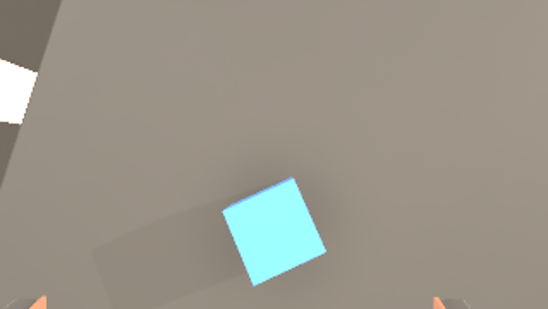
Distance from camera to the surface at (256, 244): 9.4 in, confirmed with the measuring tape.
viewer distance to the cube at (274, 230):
9.4 in
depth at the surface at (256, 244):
9.4 in
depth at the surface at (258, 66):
11 in
